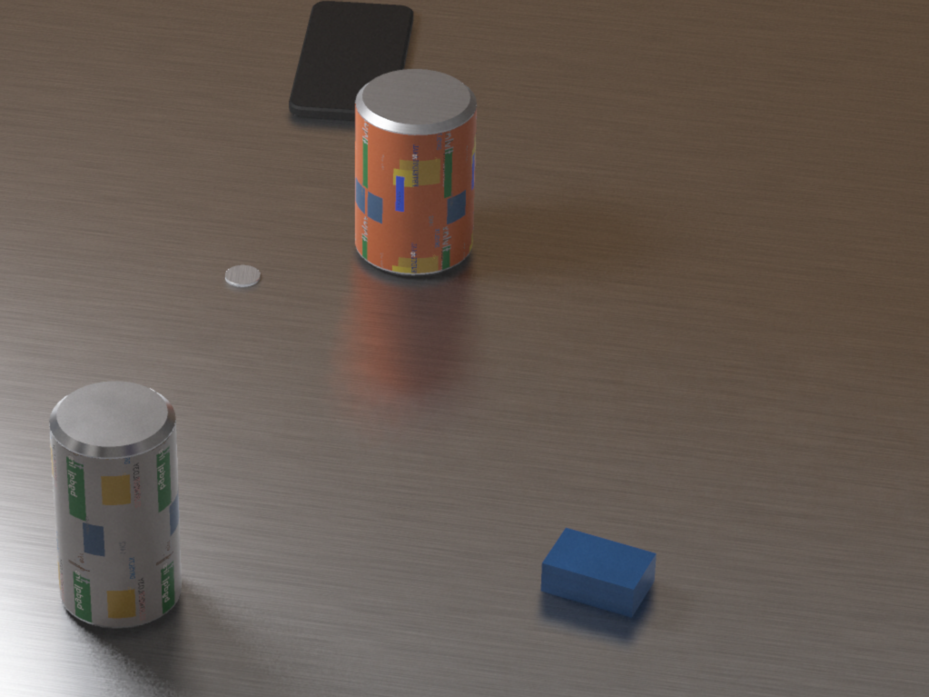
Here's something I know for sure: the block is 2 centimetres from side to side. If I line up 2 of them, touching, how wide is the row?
4 centimetres
